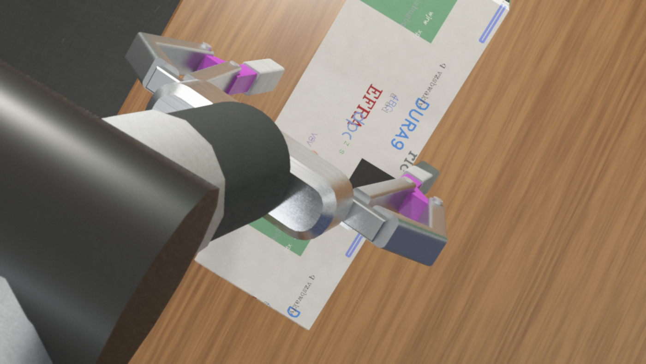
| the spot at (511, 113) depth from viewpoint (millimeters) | 929 |
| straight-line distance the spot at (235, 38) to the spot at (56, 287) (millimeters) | 632 |
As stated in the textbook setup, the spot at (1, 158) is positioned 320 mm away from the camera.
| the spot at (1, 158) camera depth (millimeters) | 320 |
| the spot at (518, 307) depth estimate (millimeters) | 906 |
